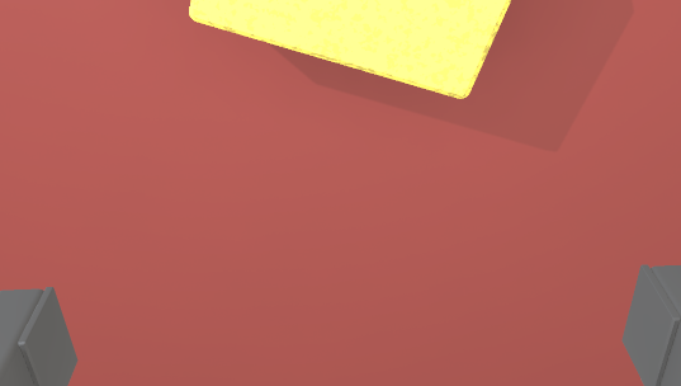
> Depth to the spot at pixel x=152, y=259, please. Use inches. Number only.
11.1
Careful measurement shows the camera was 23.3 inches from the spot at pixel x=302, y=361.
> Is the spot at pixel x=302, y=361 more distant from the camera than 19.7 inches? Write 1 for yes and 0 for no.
1
